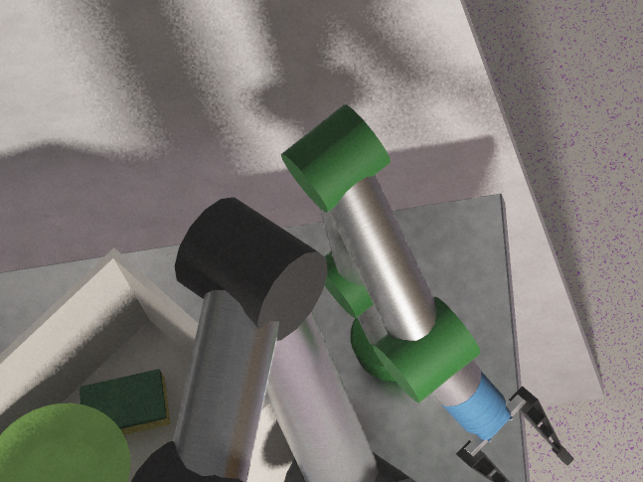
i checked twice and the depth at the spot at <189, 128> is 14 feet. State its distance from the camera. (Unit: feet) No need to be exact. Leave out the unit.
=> 14
